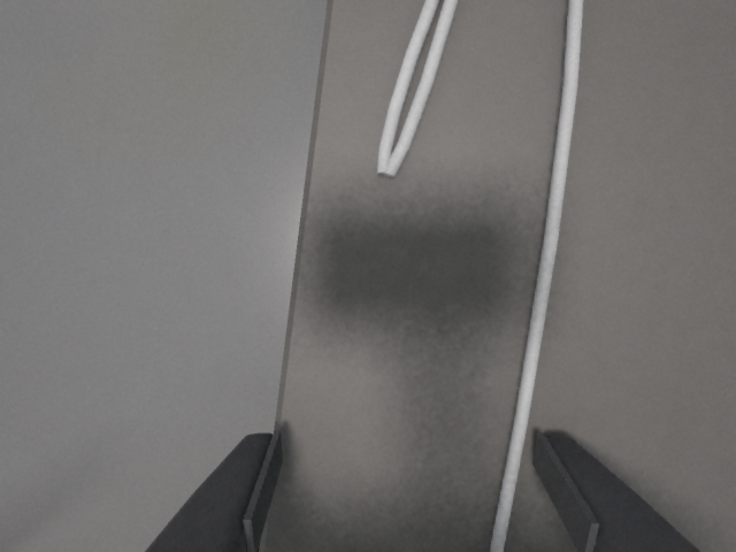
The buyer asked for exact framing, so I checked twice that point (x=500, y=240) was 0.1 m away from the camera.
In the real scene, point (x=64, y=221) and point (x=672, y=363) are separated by 1.004 m, point to point.
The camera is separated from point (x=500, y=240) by 0.1 m.
